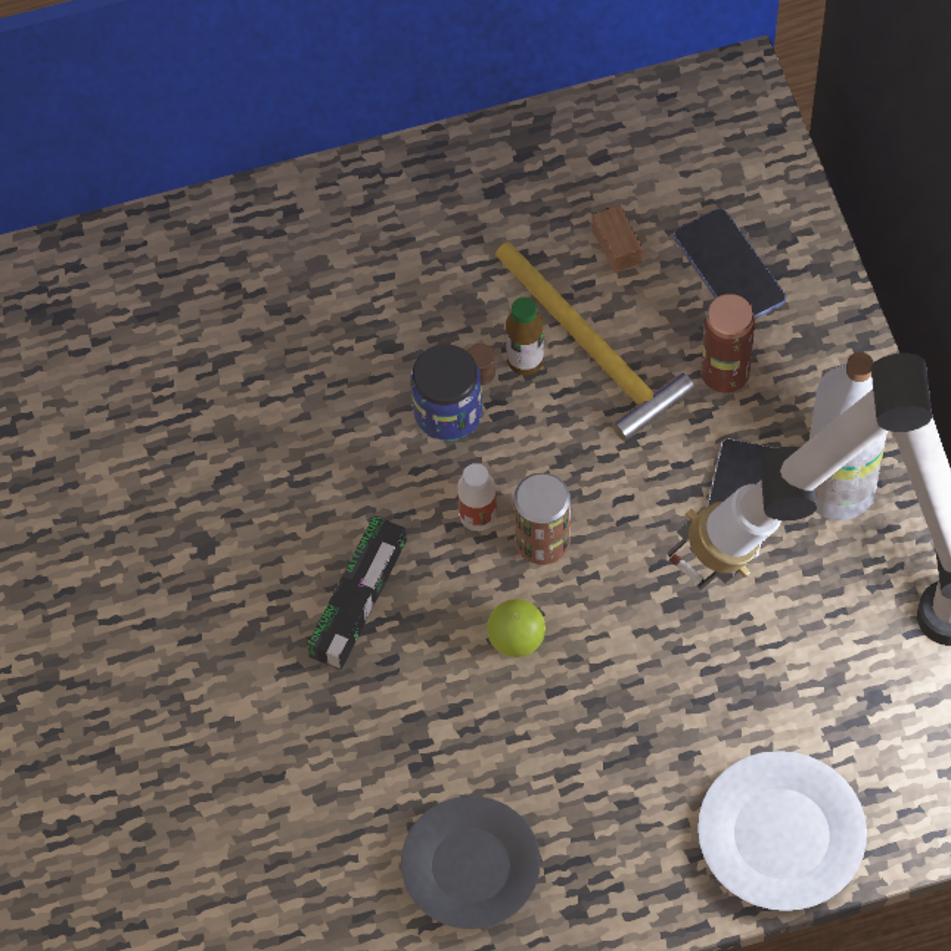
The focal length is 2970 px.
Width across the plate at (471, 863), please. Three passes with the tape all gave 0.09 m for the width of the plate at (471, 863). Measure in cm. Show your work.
Actual size = 9.0 cm, as given
There's nothing to calculate: the width is 9.0 cm.
